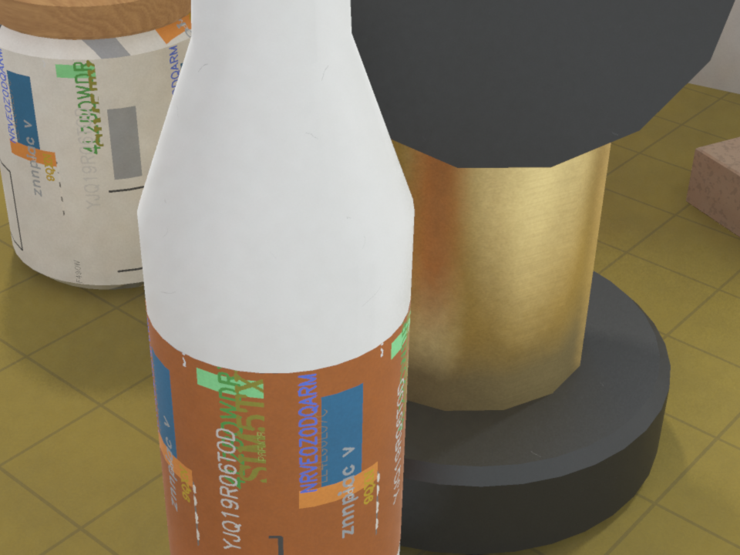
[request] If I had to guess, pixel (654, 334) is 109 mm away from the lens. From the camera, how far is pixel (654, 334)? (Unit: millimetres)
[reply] ~407 mm
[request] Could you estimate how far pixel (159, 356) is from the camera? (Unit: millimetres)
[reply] ~269 mm
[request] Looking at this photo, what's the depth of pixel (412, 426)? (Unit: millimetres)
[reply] ~364 mm
